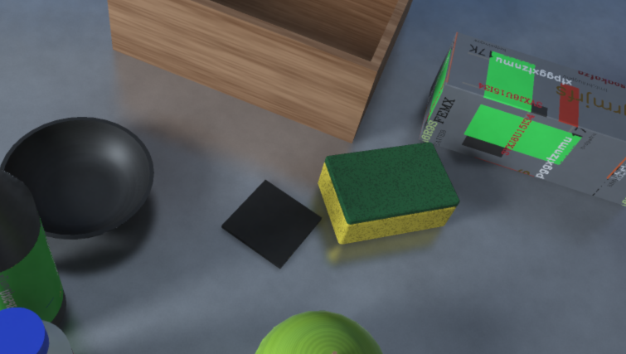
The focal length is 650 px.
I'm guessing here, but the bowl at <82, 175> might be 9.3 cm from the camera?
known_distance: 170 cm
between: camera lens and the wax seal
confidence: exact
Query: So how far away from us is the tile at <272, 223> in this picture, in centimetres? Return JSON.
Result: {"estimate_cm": 48.3}
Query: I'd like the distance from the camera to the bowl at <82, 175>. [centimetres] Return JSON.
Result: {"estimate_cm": 47.9}
